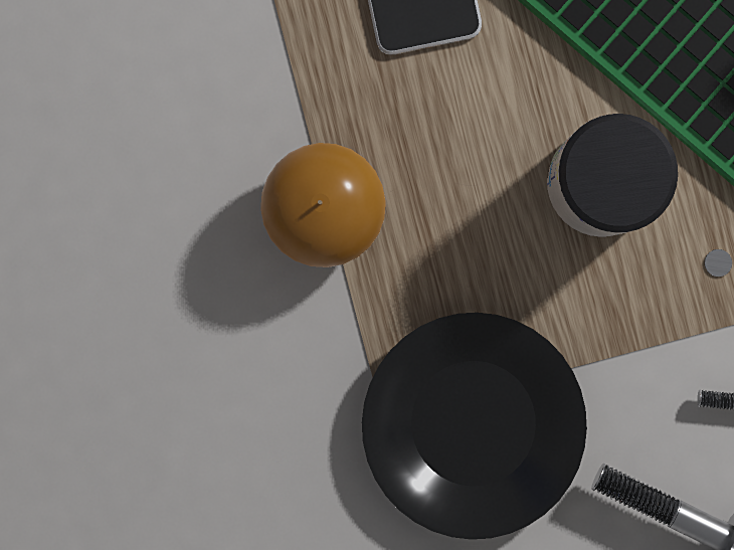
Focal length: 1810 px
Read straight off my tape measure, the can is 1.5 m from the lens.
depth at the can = 1.5 m
